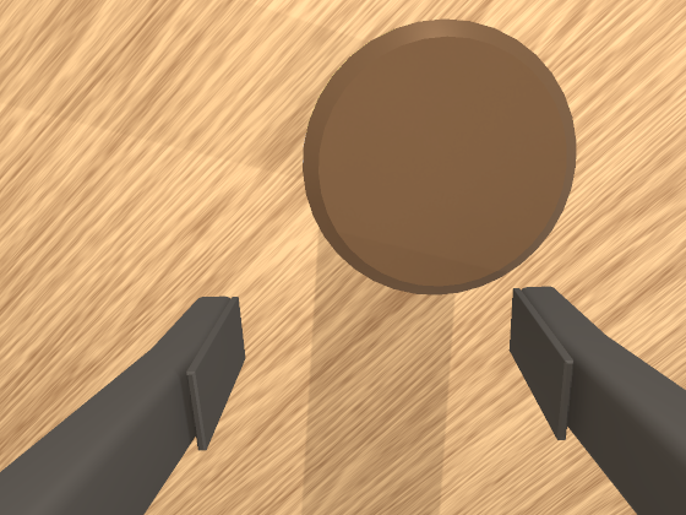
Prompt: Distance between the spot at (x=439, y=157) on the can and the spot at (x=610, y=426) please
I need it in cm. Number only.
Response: 6.4

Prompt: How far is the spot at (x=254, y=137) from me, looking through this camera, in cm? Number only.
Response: 23.4

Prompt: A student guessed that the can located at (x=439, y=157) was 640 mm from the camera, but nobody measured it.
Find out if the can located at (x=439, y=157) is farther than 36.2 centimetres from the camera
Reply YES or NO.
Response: NO

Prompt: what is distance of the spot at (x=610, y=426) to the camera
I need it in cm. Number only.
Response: 8.4

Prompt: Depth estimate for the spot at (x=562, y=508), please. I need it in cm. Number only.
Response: 30

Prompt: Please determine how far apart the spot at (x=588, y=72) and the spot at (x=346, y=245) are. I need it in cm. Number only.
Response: 17

